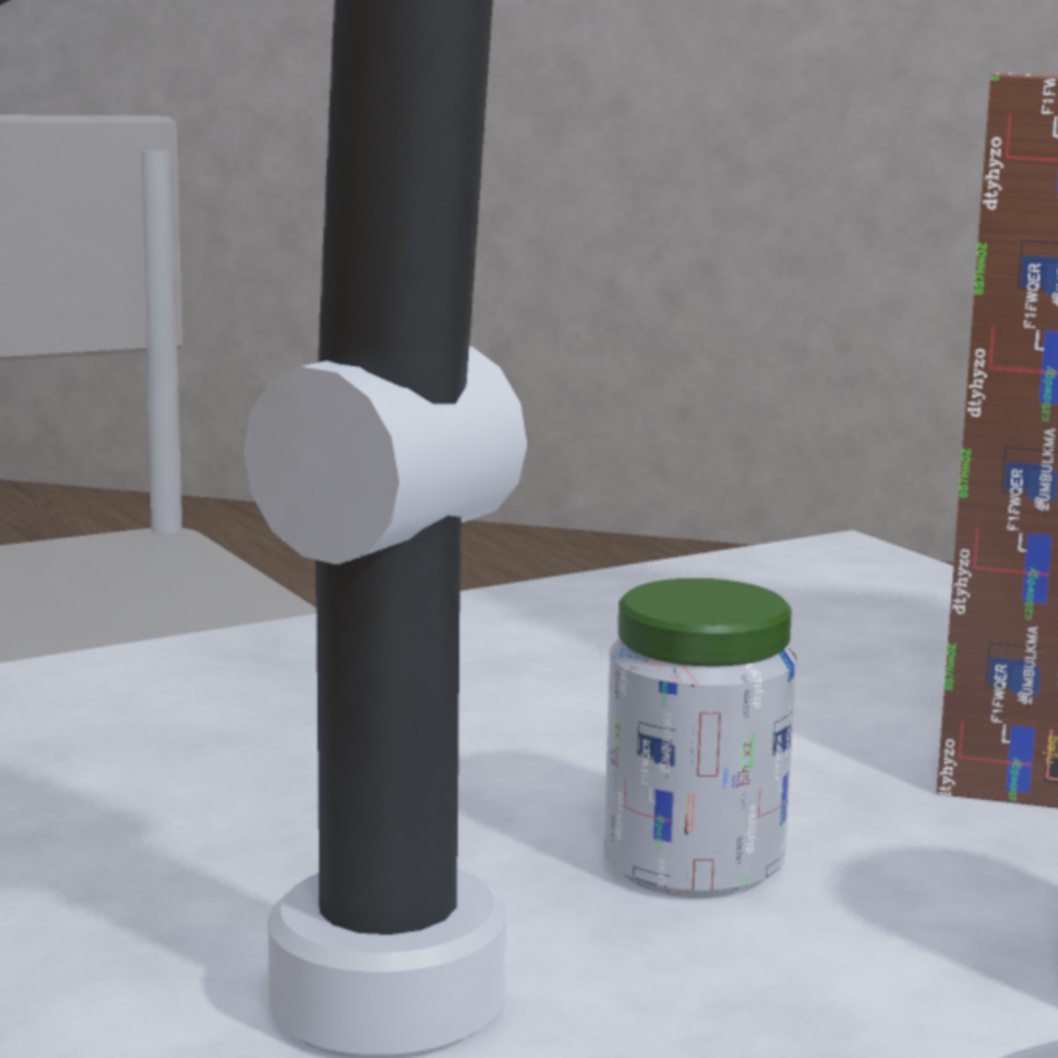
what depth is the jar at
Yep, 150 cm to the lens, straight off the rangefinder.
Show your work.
Depth ≈ 150.0 cm (your figure)
So the depth is 150.0 cm.
